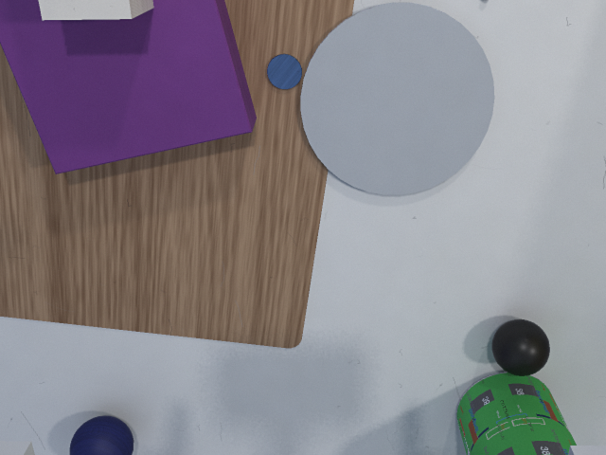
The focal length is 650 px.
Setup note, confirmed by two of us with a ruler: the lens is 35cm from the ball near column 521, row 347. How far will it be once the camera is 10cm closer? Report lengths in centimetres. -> 25cm
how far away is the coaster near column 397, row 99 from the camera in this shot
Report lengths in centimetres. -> 31.7cm
